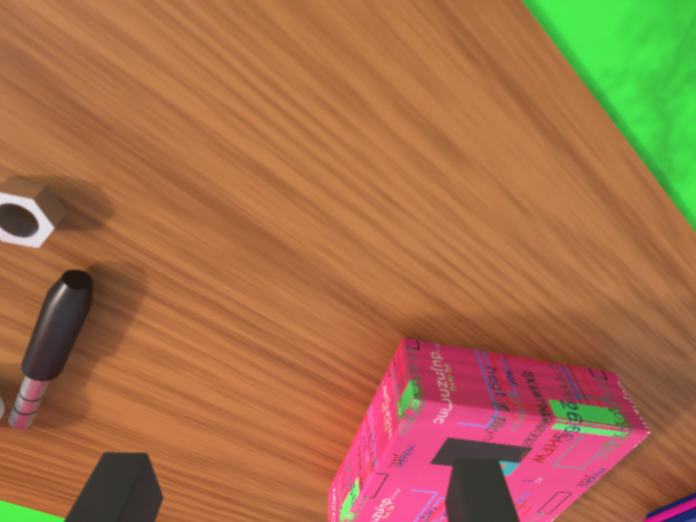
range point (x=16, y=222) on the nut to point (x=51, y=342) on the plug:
32 millimetres
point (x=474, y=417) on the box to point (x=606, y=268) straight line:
53 millimetres
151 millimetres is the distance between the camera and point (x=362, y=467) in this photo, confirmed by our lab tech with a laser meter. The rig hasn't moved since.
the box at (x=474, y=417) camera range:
125 millimetres
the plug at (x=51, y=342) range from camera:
119 millimetres
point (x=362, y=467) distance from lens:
151 millimetres
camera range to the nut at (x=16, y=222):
106 millimetres
